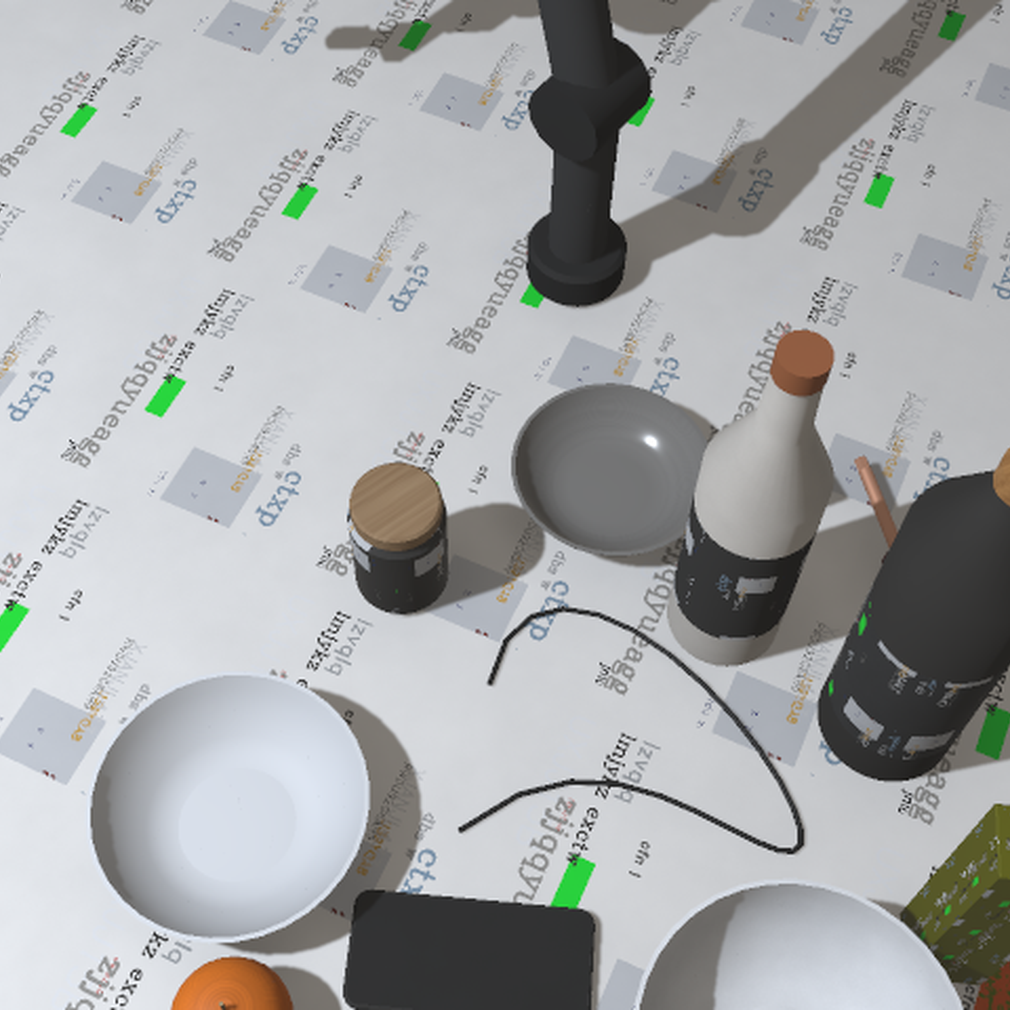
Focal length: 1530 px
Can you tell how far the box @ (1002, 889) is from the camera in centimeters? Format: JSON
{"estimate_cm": 75.9}
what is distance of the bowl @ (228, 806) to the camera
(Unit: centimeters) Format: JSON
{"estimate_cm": 96.6}
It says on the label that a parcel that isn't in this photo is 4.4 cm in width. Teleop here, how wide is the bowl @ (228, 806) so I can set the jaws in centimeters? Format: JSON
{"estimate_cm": 17.1}
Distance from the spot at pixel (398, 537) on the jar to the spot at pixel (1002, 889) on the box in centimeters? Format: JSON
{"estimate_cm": 40.3}
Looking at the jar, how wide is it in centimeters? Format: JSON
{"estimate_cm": 6.2}
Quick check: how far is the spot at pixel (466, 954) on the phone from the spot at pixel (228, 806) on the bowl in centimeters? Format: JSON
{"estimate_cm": 17.7}
